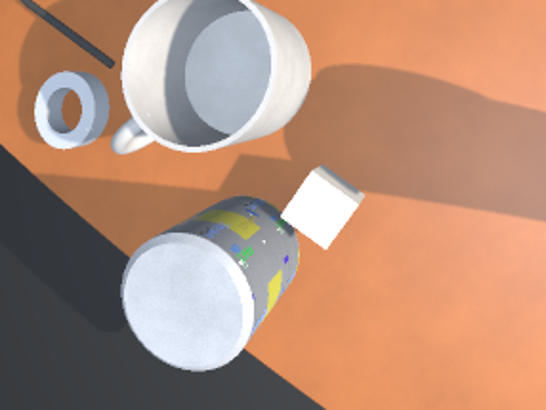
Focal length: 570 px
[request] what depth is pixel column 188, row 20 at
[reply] 327 millimetres
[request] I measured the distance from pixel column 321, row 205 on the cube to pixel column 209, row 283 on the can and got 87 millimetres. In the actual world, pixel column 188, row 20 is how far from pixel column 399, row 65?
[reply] 125 millimetres
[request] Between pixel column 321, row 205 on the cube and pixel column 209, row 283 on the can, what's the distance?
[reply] 87 millimetres
